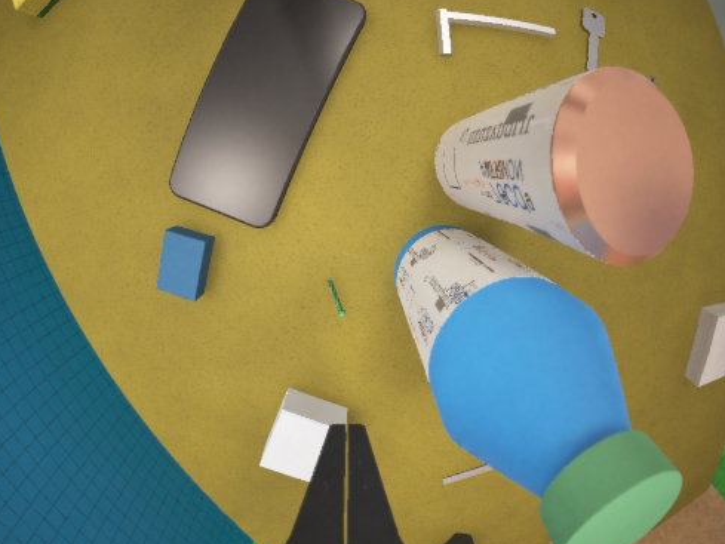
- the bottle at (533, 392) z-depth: 7.2 cm.
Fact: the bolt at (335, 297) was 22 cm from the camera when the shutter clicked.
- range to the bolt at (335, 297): 22 cm.
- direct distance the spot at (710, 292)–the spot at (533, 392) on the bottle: 33 cm.
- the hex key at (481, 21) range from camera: 17.3 cm.
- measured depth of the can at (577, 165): 7.1 cm.
